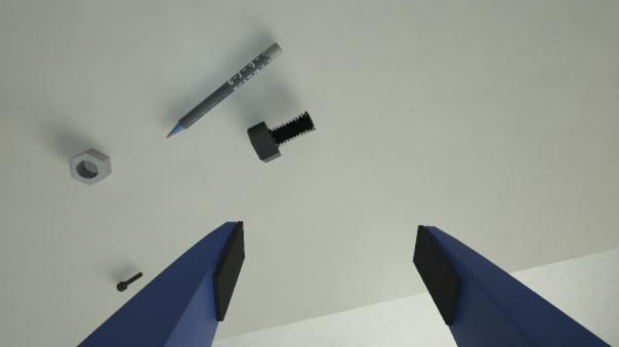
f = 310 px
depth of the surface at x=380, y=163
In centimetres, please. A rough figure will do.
32 cm
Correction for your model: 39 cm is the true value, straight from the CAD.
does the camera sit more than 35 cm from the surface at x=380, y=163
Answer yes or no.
yes
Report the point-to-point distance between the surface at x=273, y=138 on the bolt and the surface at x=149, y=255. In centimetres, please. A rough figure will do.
22 cm
